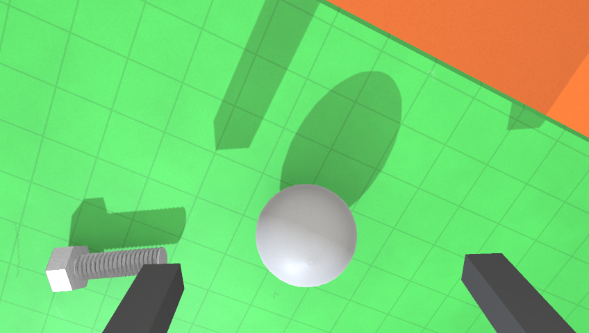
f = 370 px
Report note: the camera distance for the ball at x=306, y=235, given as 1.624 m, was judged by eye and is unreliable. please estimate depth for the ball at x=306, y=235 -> 0.13 m
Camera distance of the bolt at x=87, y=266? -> 0.16 m
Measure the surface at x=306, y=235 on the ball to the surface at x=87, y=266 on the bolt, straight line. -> 0.101 m
